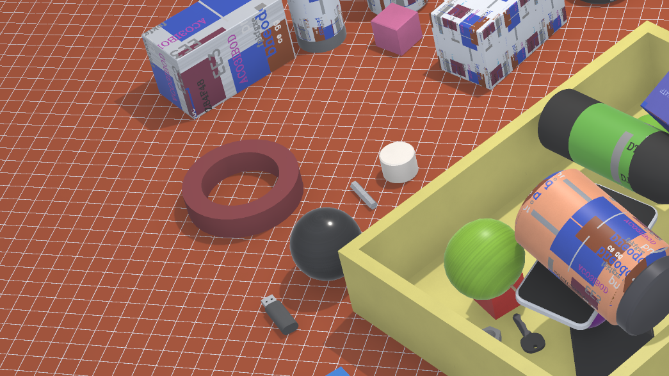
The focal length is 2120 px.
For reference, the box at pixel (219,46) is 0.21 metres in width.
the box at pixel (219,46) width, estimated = 0.21 metres
